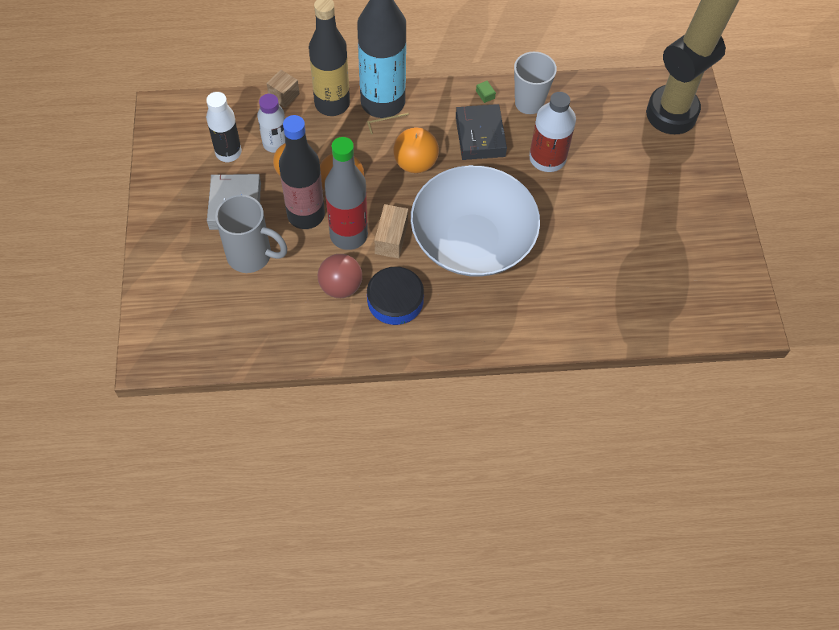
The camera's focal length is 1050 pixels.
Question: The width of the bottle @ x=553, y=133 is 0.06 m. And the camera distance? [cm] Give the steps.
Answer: Actual size = 6.0 cm (from the question)
Edge pixels: (534, 127), (571, 135)
Size in the image = √((571 − 534)² + (135 − 127)²) = 38 px
Depth = focal length × actual size ÷ size in the image = 1050 × 6.0 ÷ 38 = 165.8 cm
